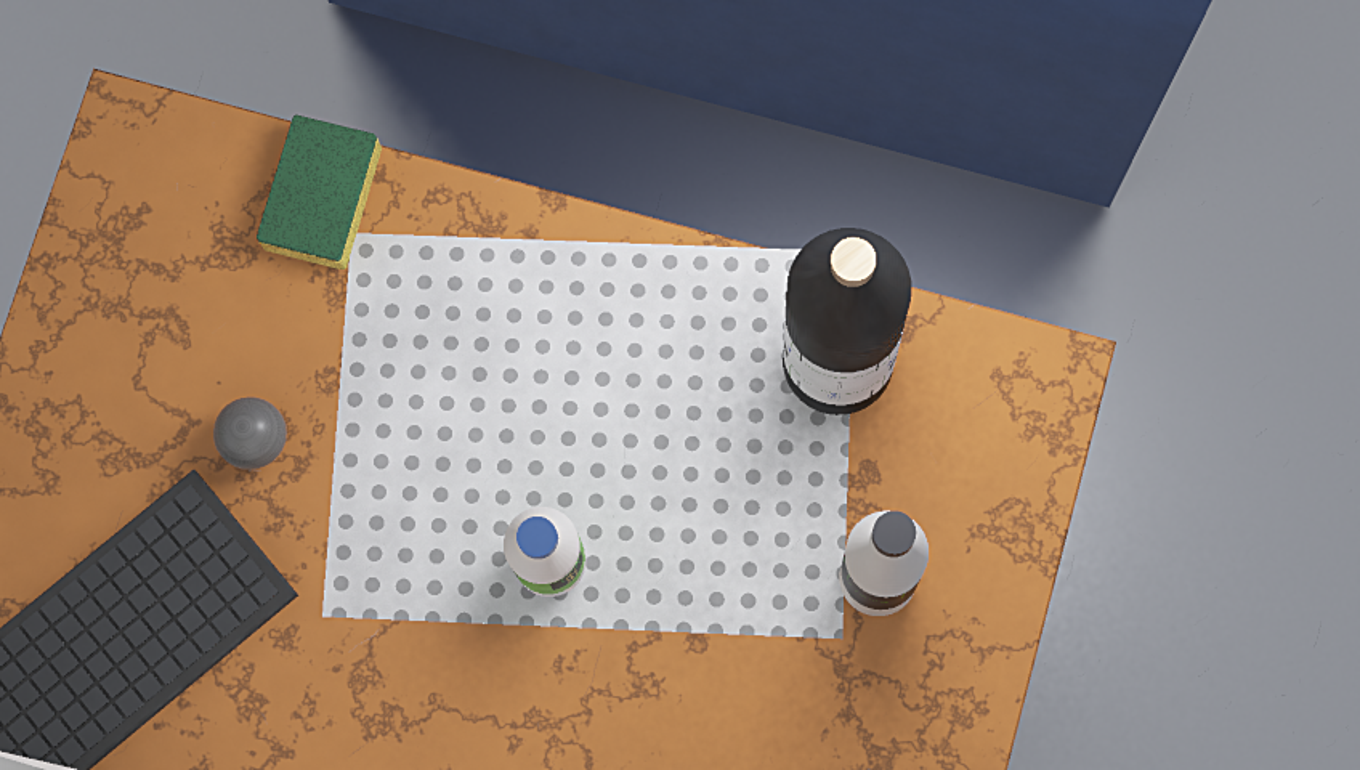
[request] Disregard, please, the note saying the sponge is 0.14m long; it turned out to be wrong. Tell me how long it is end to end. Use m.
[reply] 0.11m
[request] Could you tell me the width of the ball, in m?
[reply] 0.06m
